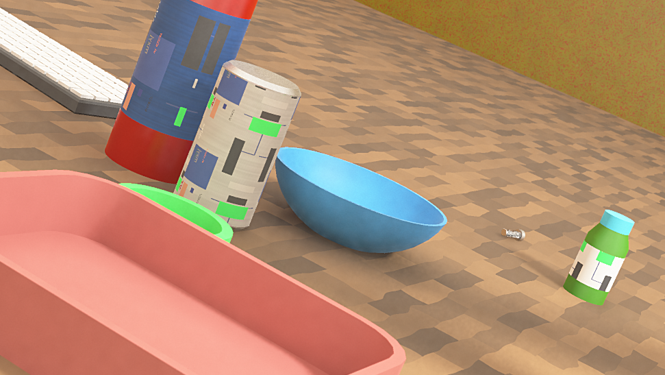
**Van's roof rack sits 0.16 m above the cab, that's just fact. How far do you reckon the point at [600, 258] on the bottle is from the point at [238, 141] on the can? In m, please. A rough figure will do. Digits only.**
0.44

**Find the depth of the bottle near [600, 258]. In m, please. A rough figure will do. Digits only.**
1.29

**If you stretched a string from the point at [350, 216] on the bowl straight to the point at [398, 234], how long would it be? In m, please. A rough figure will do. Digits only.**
0.04

